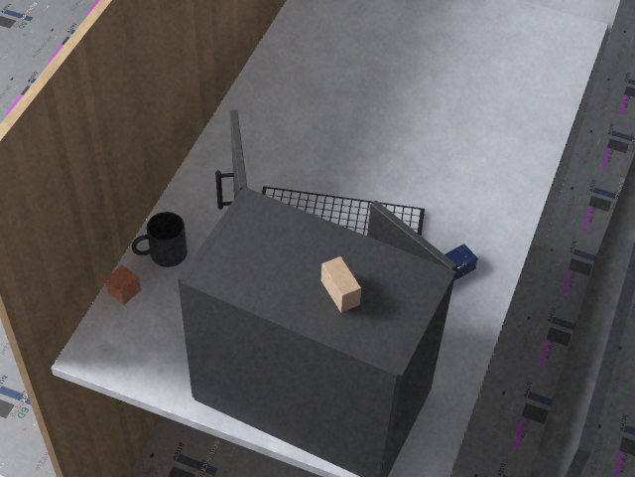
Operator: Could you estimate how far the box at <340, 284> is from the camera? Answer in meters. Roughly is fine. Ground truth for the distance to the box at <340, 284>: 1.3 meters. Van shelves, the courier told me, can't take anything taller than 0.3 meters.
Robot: 1.3 meters
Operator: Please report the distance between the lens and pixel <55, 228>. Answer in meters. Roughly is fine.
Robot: 1.6 meters
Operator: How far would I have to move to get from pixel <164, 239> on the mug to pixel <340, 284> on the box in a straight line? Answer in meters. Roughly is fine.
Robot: 0.5 meters
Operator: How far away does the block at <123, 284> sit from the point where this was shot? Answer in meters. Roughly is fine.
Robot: 1.6 meters
